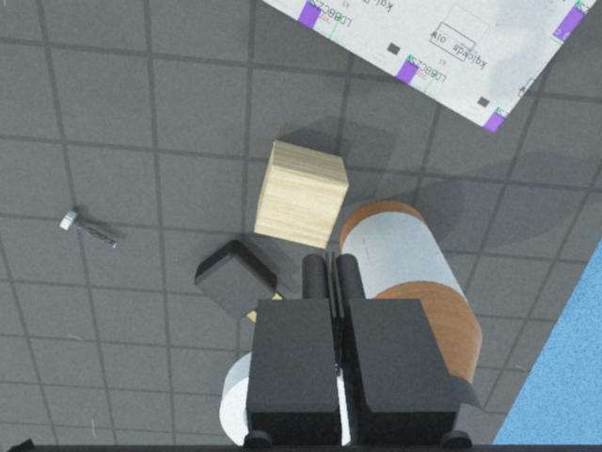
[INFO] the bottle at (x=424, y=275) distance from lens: 20.7 cm
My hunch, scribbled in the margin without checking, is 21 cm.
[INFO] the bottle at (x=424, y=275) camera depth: 20.7 cm
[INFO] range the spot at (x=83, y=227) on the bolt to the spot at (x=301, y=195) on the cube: 14.5 cm
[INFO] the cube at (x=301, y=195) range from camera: 22.6 cm
